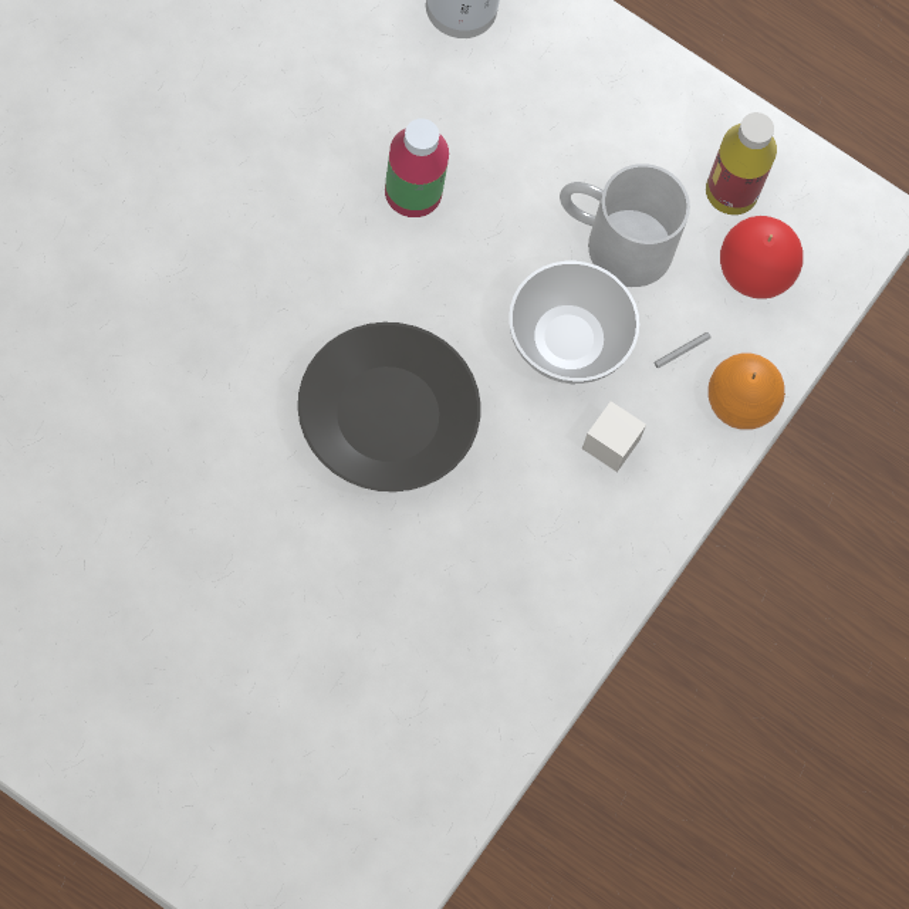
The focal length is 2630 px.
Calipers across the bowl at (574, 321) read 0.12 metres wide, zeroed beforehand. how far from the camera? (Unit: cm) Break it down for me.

True size = 12.0 cm (your figure)
Opposite edges: (510, 322), (638, 322)
Apparent size = 638 − 510 = 128 px
Distance from the camera = focal length × true size / apparent size = 2630 × 12.0 / 128 = 246.6 cm
